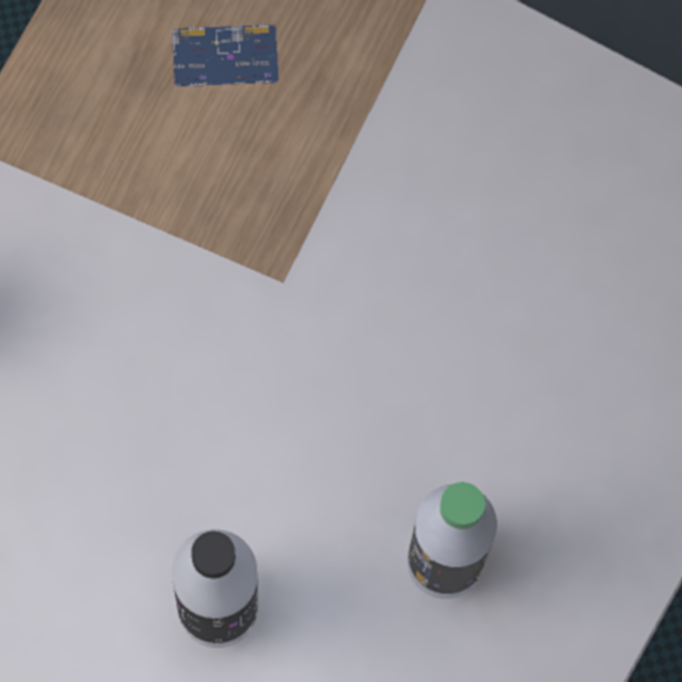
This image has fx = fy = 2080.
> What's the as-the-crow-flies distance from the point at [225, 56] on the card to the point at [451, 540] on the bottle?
approximately 0.49 m
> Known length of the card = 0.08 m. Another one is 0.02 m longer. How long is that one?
0.1 m
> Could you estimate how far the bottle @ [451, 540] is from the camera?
approximately 1.37 m
